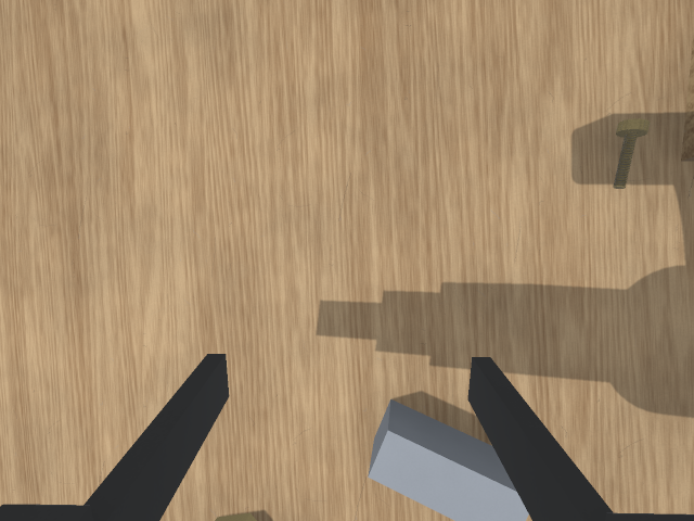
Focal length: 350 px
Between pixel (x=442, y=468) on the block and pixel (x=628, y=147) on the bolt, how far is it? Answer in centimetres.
I get 17.2 centimeters.
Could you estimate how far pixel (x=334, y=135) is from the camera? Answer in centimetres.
19.3 centimeters from the camera.
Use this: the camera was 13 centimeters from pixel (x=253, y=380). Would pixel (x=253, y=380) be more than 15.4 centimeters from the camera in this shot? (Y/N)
N
